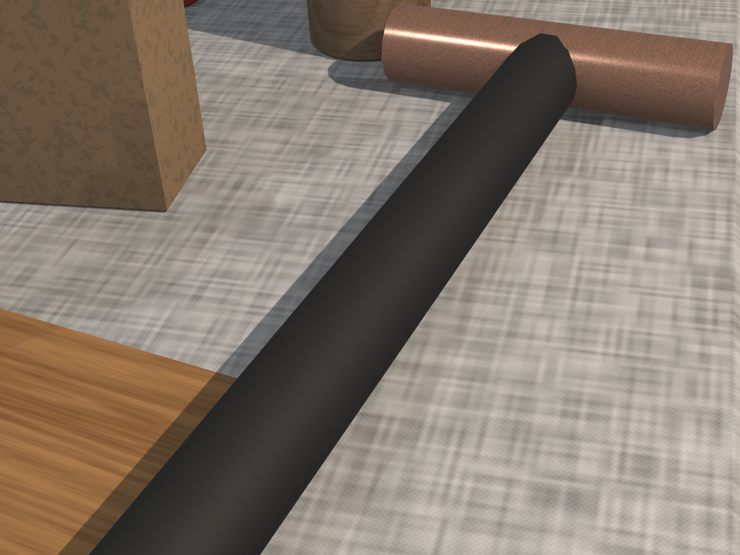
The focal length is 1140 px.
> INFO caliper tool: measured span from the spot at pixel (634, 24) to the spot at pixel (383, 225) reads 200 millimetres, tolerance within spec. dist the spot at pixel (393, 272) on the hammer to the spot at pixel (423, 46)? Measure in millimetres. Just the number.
137
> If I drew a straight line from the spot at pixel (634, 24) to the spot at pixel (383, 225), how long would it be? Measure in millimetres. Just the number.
200
